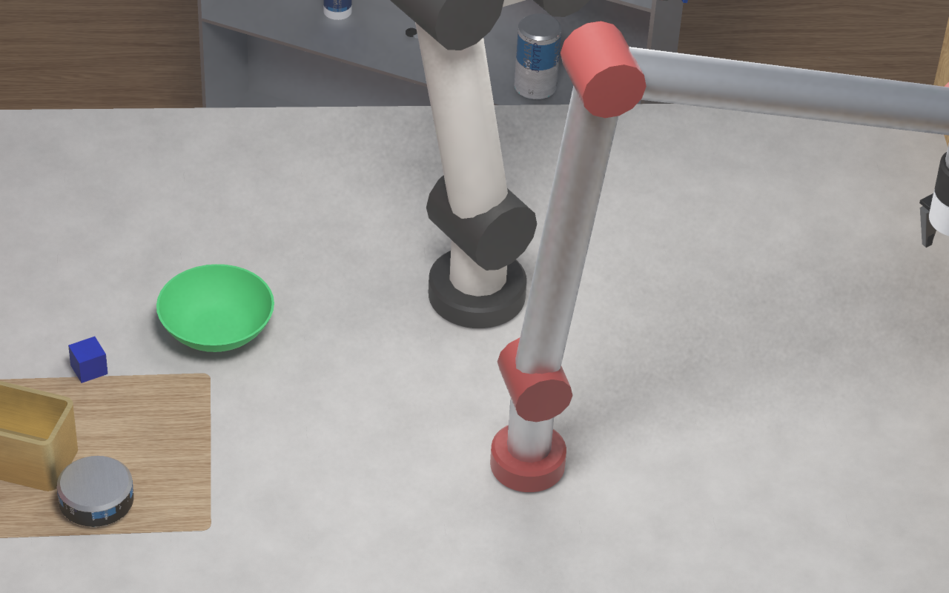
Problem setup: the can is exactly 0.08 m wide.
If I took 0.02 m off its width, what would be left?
0.06 m
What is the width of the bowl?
About 0.13 m
